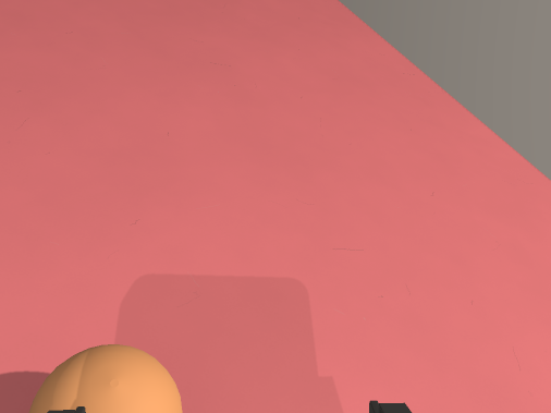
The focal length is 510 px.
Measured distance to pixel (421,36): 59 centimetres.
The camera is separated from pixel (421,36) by 59 centimetres.
